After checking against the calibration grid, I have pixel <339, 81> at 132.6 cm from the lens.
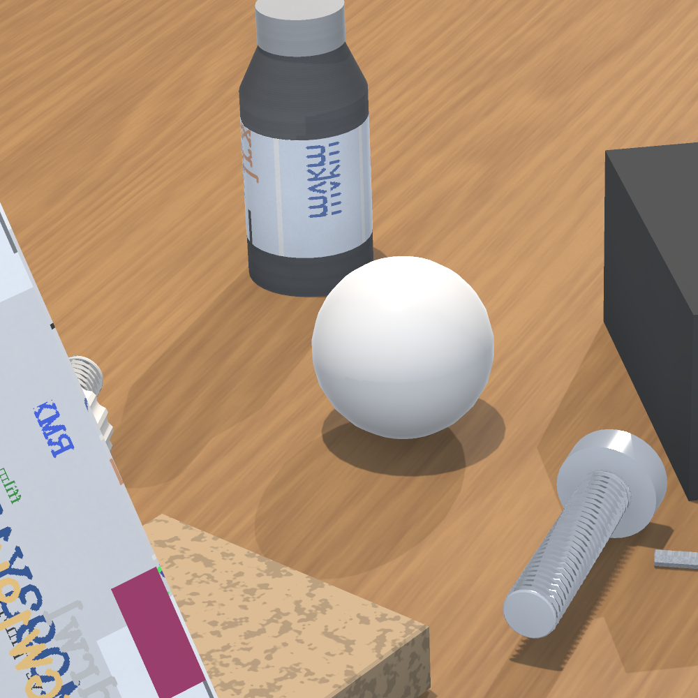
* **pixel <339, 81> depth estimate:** 132.6 cm
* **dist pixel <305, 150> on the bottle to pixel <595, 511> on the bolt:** 28.3 cm
